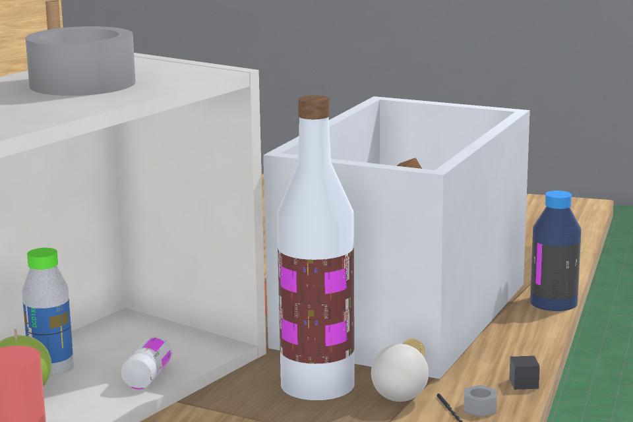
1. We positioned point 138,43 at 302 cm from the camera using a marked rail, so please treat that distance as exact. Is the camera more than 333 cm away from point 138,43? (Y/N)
N
